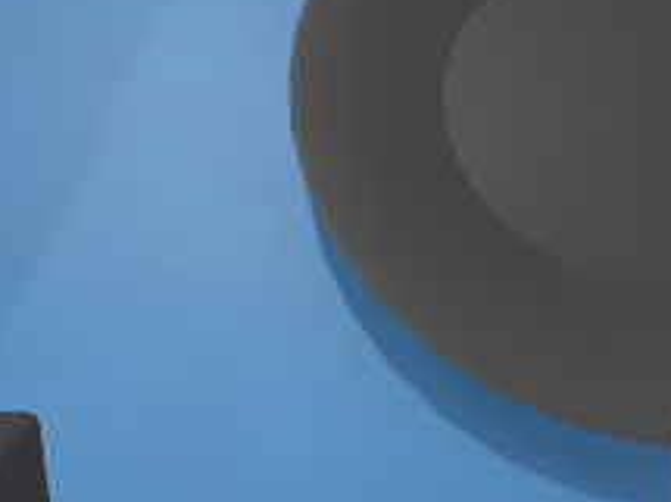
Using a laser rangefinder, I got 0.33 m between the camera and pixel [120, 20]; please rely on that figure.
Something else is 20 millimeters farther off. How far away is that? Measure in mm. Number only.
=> 350
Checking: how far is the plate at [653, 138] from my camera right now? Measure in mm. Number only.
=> 295
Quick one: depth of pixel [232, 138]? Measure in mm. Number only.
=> 307
